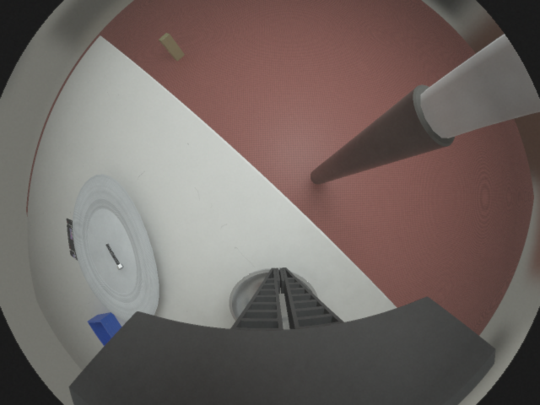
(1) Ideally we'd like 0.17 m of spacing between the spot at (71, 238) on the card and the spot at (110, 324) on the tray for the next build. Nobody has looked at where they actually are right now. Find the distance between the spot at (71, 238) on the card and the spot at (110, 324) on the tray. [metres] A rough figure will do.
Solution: 0.2 m
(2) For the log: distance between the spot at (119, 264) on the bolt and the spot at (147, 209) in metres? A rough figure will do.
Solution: 0.1 m
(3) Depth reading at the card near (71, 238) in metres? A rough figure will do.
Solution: 0.21 m
